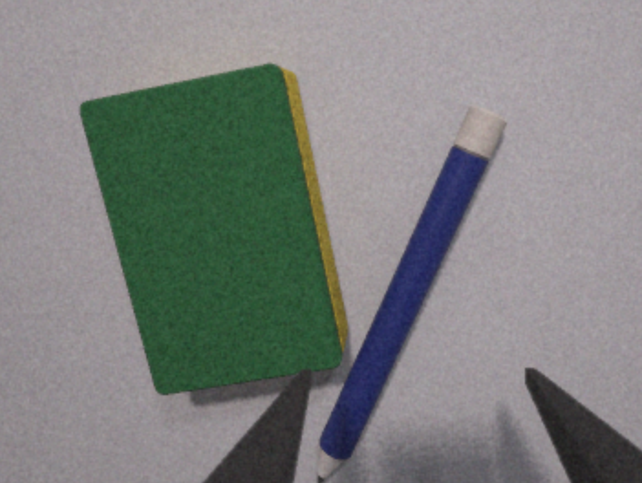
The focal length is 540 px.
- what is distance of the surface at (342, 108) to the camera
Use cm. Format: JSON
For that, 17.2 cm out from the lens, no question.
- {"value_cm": 17.2}
